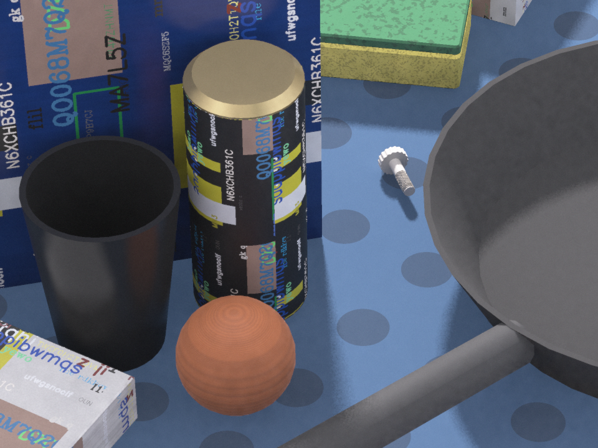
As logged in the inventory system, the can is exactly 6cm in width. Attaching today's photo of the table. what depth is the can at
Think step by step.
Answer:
Actual size ≈ 6.0 cm, as given
Edge pixels: (187, 181), (305, 179)
Apparent size = √((305 - 187)² + (181 - 179)²) = 118 px
Focal length ≈ 2810 px
Distance from the camera = focal length × actual size / apparent size = 2810 × 6.0 / 118 = 142.9 cm
